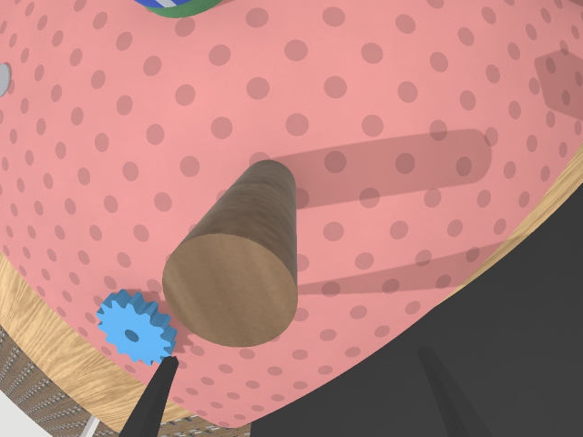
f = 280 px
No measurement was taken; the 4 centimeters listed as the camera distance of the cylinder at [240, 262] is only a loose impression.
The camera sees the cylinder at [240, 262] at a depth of 5 centimeters.
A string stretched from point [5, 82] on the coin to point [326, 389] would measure 55 centimeters.
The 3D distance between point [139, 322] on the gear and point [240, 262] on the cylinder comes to 13 centimeters.
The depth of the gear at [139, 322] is 14 centimeters.
